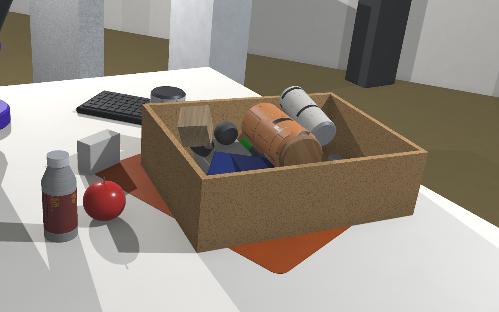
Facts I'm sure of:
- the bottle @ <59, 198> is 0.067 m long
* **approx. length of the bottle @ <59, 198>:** 0.067 m
